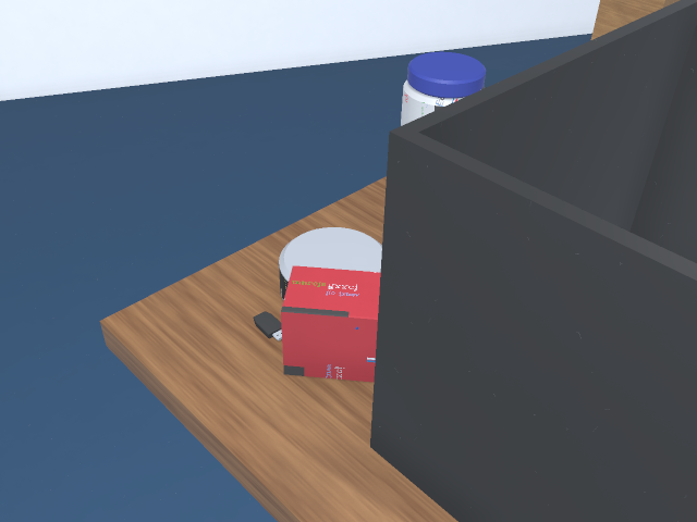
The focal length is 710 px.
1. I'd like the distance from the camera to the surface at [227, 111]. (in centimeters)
It's about 270.5 centimetres away.
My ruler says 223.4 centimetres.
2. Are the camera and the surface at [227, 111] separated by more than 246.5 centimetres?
no
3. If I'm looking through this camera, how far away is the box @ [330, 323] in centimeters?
38 centimetres from the camera.
